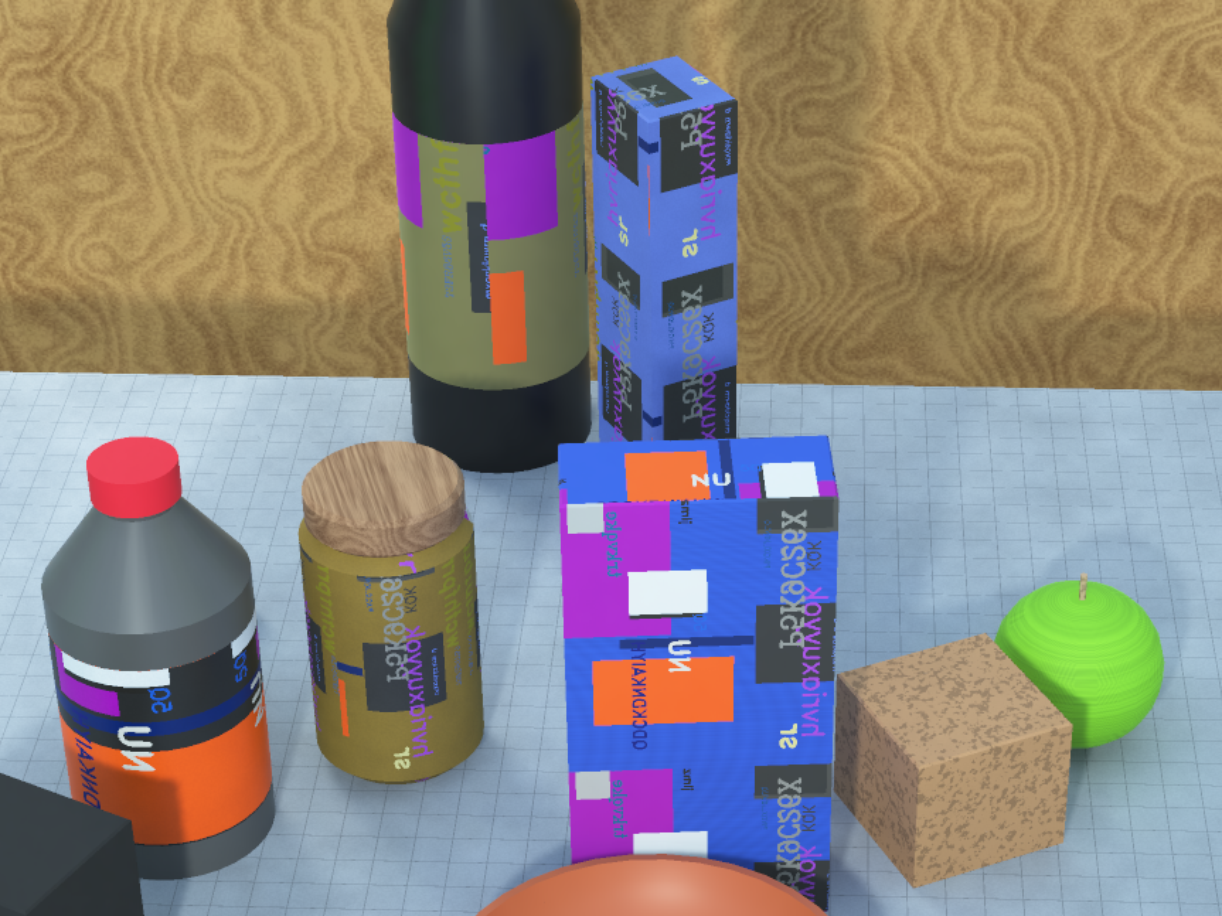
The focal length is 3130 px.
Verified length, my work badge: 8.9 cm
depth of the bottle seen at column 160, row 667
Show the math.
Actual size ≈ 15.6 cm
Opposite edges: (126, 437), (187, 876)
Apparent size = √((187 - 126)² + (876 - 437)²) = 443 px
Distance from the camera = focal length × actual size / apparent size = 3130 × 15.6 / 443 = 110.2 cm
